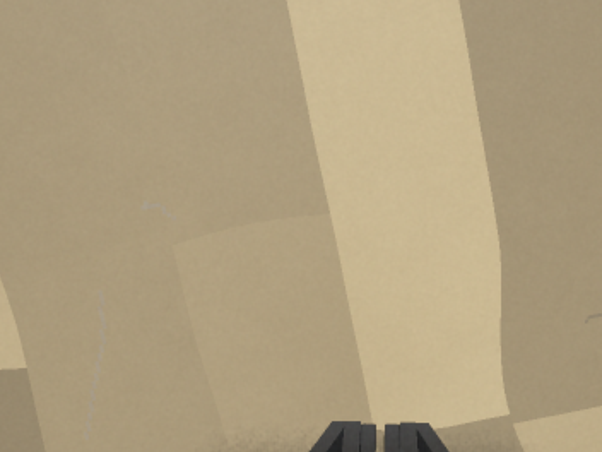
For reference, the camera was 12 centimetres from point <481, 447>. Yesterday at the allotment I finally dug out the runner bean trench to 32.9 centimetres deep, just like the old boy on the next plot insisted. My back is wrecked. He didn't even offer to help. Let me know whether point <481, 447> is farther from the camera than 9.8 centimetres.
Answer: Yes
